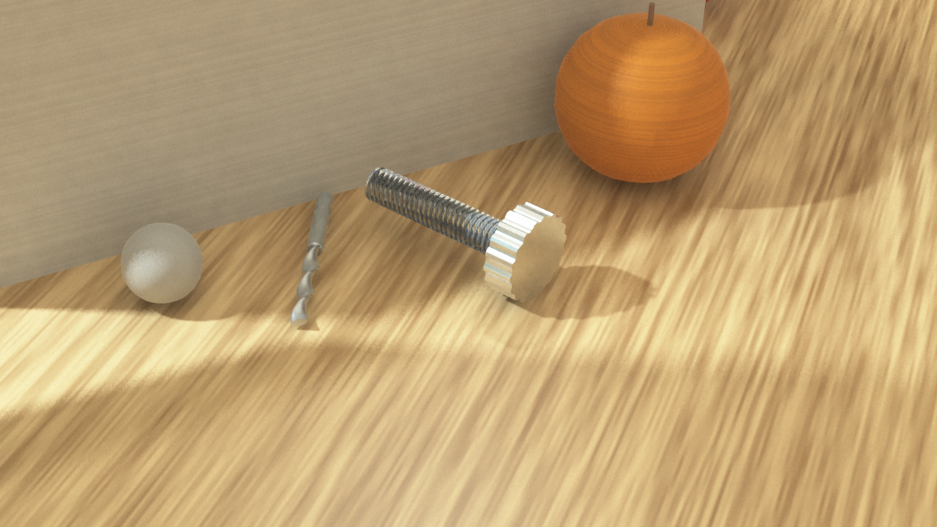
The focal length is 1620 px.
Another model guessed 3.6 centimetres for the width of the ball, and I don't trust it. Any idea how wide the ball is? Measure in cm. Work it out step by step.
Distance from the camera ≈ 63.7 cm
Edge pixels: (121, 263), (202, 263)
Size in pixels = 202 − 121 = 81 px
Real size = distance from the camera × size in pixels / focal length = 63.7 × 81 / 1620 = 3.2 cm
